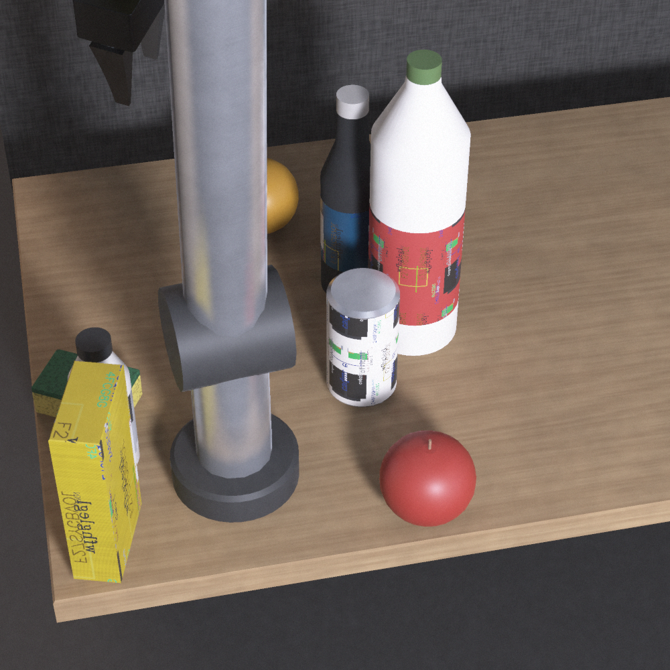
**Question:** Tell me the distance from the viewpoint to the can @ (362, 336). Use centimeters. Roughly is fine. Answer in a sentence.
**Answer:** It's about 142 cm away.

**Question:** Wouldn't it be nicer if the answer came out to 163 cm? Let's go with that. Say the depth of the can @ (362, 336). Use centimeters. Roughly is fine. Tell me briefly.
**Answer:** Close to 142 cm.

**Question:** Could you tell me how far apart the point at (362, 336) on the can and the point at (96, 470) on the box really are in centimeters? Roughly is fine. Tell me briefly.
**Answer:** Estimated: 29 cm.

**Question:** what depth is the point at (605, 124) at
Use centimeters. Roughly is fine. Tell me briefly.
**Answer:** About 180 cm.

